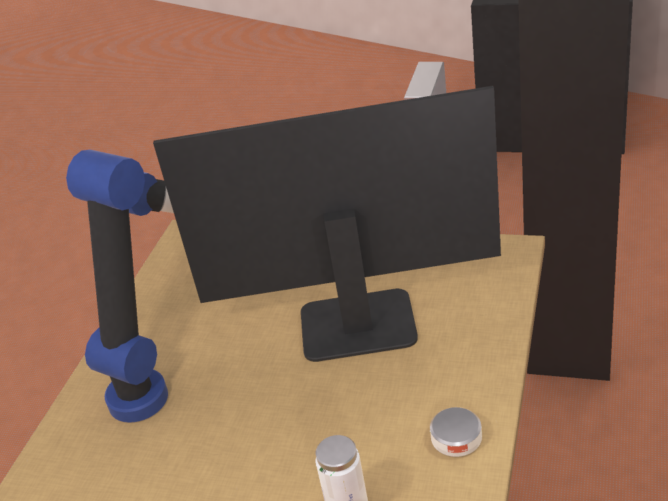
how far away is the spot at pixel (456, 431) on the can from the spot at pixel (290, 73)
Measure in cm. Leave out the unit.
357

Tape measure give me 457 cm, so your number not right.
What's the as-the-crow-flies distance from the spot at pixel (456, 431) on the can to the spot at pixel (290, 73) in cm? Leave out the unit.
457

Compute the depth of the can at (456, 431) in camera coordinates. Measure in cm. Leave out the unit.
199

